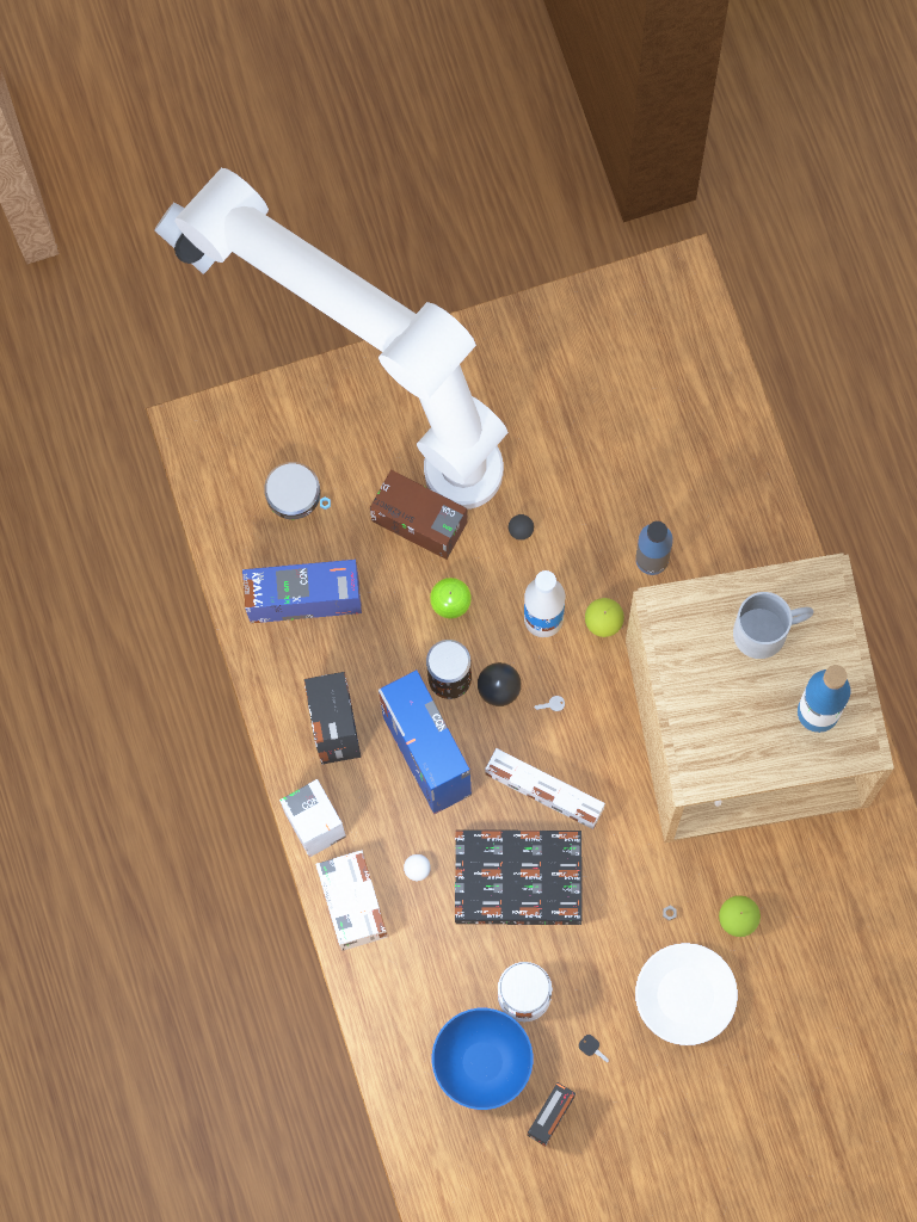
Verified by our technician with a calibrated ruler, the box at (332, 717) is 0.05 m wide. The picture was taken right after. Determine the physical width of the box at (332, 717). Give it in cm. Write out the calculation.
True size ≈ 5.0 cm, as given
So the width is 5.0 cm.
